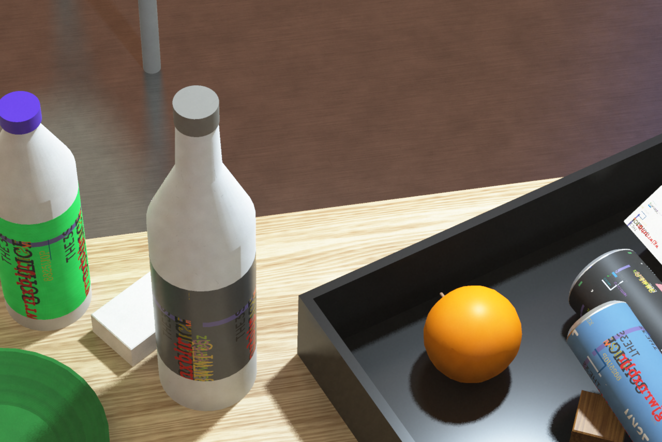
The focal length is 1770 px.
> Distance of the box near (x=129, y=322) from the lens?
1.37 m
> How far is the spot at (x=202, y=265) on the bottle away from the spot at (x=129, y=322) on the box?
0.18 m
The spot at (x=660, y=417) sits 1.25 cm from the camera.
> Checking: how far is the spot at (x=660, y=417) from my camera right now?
I think there's been a mix-up: it looks like 1.25 m, not 1.25 cm.
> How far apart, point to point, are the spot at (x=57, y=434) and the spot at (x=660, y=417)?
0.44 m
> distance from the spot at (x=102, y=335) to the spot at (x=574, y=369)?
0.37 m
